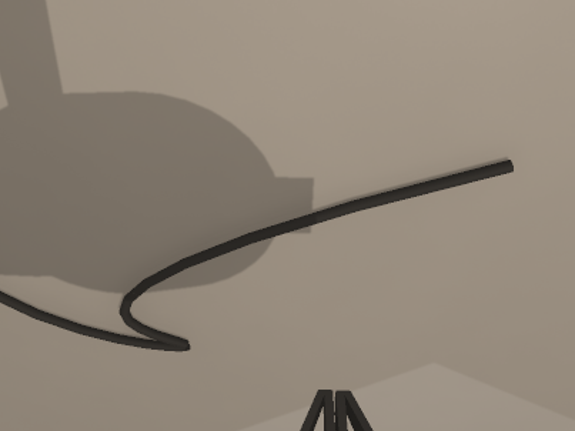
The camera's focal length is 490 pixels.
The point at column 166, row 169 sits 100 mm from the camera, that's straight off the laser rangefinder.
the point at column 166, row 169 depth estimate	100 mm
